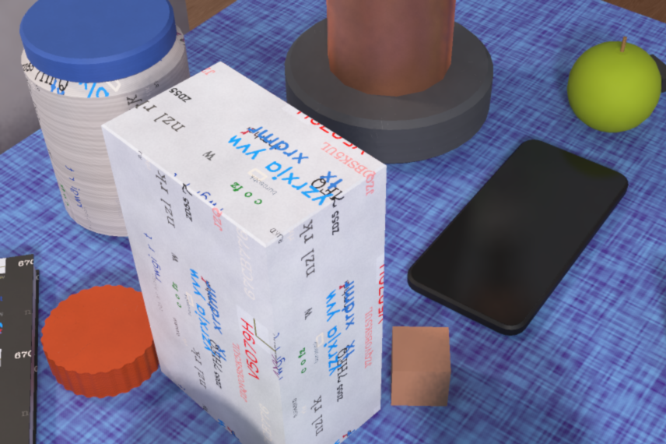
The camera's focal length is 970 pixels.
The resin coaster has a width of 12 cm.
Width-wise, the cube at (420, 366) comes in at 2.9 cm.
